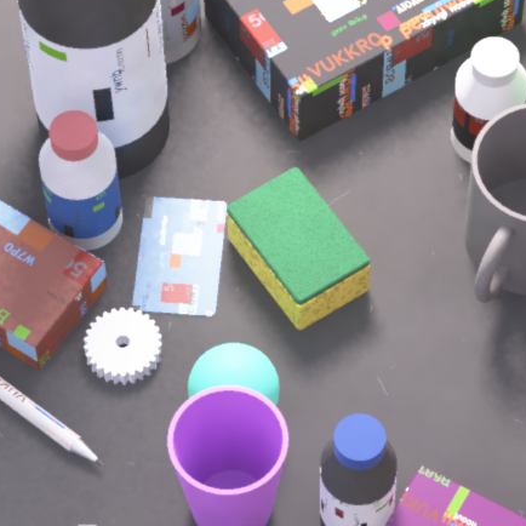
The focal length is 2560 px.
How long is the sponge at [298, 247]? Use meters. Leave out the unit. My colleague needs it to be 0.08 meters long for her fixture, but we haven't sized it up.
0.09
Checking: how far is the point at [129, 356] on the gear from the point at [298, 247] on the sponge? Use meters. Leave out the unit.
0.13
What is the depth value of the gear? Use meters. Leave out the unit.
1.62
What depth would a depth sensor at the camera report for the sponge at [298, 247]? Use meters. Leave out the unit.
1.62
